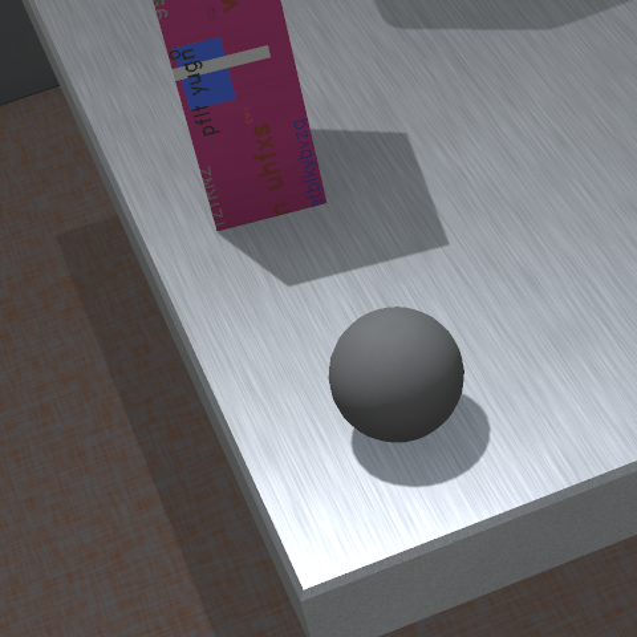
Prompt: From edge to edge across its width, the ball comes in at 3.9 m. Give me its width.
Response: That 3.9 m doesn't fit this picture. I'd estimate 3.9 centimetres.

